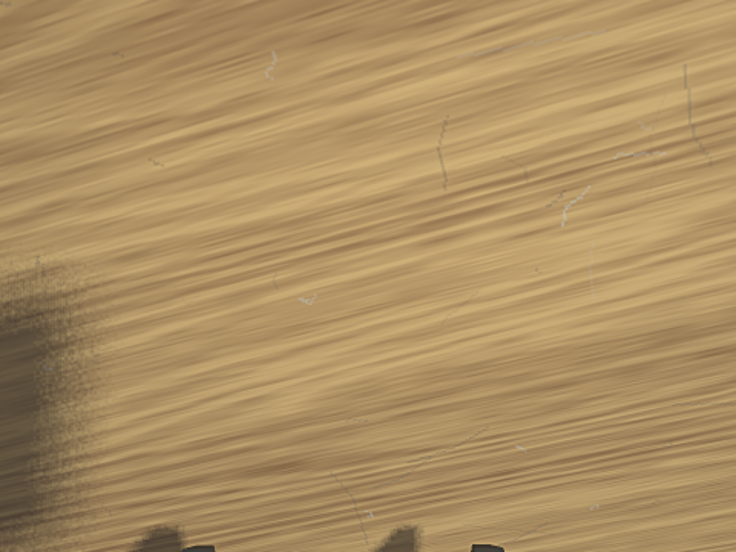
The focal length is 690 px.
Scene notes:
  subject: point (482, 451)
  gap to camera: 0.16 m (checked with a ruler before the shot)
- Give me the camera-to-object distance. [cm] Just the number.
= 16
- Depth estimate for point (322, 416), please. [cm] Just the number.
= 15.2
